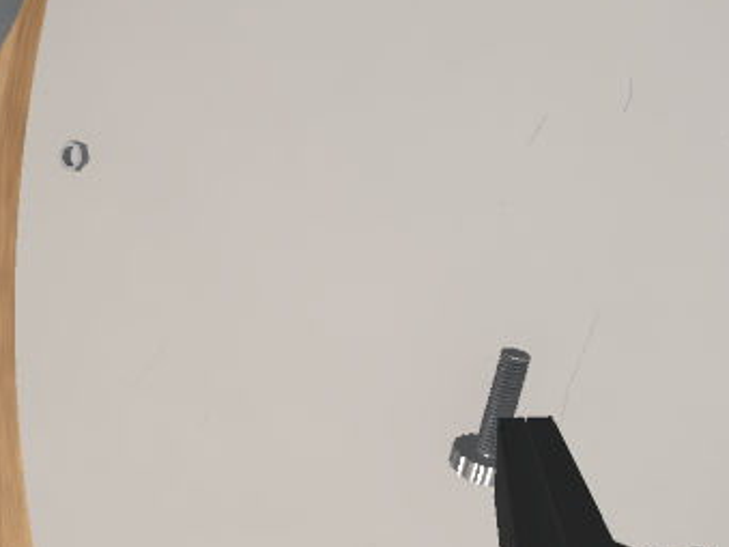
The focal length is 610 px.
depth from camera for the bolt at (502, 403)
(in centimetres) 18.4 cm
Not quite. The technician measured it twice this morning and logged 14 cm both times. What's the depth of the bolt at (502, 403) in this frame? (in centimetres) 14 cm
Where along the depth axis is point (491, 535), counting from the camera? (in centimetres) 16.1 cm
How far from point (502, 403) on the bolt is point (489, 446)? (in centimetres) 1.2 cm
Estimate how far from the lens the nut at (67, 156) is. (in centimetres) 15.3 cm
